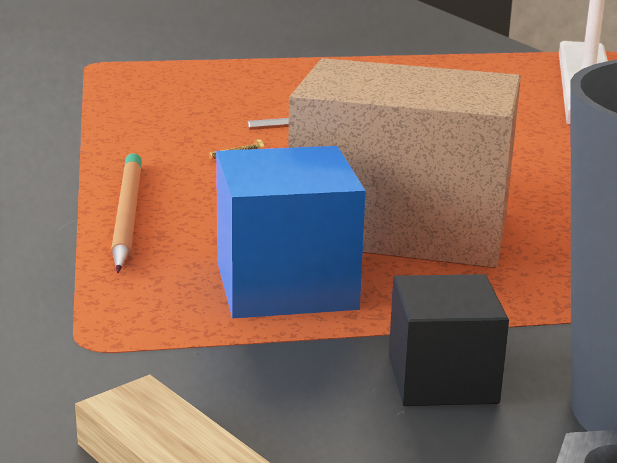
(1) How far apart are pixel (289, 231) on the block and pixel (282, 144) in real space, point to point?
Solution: ~19.9 cm
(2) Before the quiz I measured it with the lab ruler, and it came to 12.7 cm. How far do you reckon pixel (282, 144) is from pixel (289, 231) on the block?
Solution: It's 12.7 cm.
